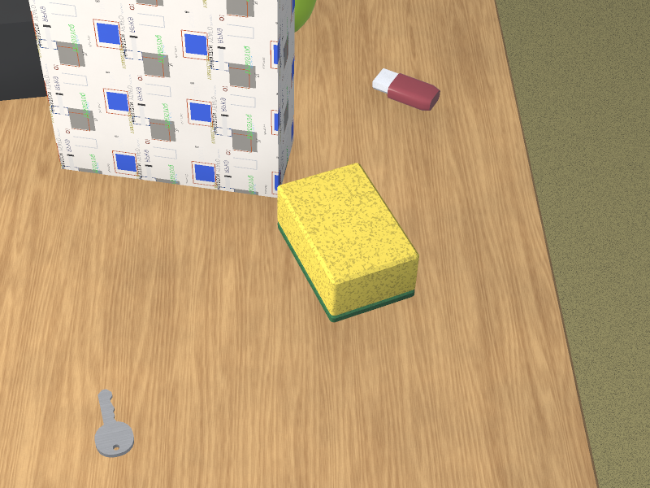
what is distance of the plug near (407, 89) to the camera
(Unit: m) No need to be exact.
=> 0.91 m
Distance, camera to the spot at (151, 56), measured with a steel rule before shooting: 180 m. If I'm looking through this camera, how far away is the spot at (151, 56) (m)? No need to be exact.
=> About 0.77 m, going by the photo. Is 180 m a typo?
